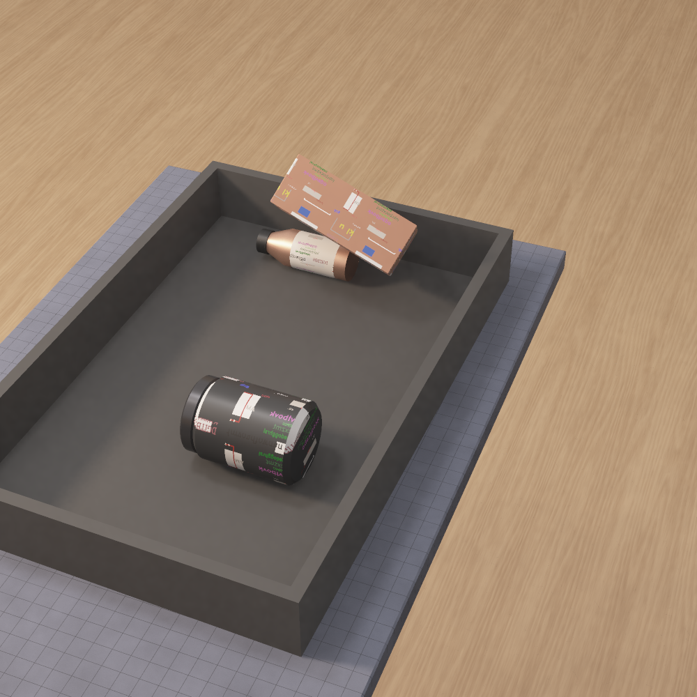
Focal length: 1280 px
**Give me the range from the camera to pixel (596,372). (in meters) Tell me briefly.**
The z-distance from the camera to pixel (596,372) is 2.8m.

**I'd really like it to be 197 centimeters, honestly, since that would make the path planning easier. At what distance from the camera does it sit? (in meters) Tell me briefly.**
Pixel (596,372) has a depth from the camera of 2.8m.

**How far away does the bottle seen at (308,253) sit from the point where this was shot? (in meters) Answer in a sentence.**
The bottle seen at (308,253) has a depth from the camera of 1.53m.

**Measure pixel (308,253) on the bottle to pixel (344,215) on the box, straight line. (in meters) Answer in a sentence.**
A string stretched from pixel (308,253) on the bottle to pixel (344,215) on the box would measure 0.12m.

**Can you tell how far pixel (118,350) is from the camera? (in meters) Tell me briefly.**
The distance between the lens and pixel (118,350) is 1.45m.

